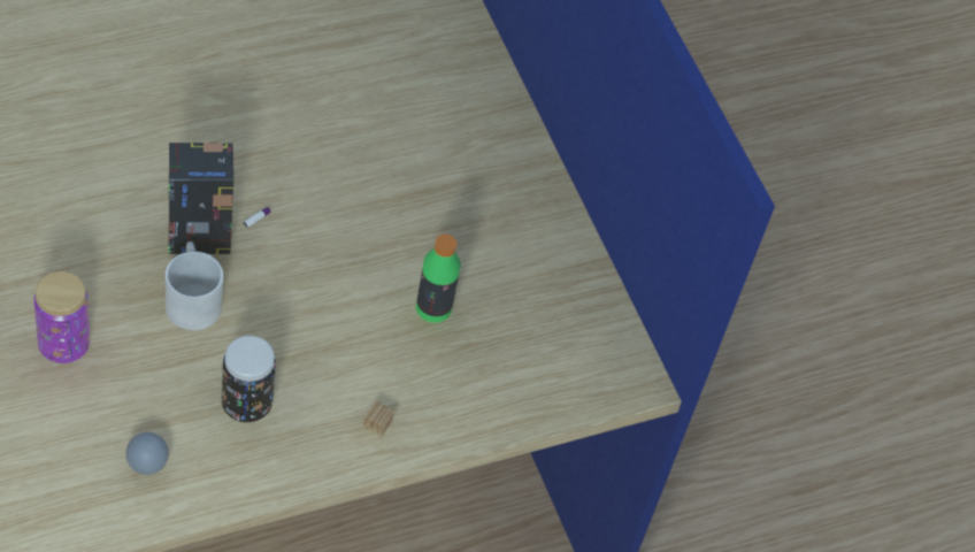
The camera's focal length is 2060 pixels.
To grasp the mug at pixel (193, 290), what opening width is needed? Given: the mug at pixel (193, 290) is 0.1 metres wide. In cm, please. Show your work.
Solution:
True span = 10.0 cm (from the question)
There's nothing to calculate: the width is 10.0 cm.
